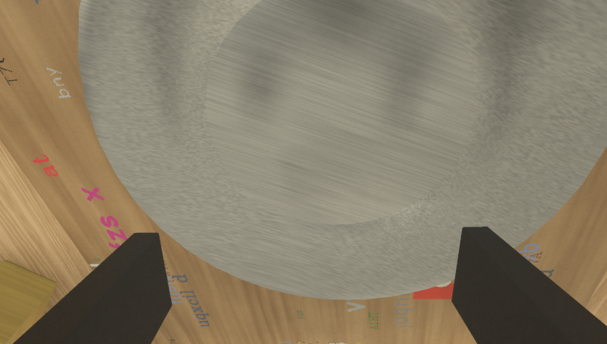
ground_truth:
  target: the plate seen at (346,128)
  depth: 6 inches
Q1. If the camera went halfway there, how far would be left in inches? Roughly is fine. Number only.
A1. 3

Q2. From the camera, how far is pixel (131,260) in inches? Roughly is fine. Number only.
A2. 3

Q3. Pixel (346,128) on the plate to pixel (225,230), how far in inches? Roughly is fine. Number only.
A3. 3

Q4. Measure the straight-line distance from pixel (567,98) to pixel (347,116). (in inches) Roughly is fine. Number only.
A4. 3

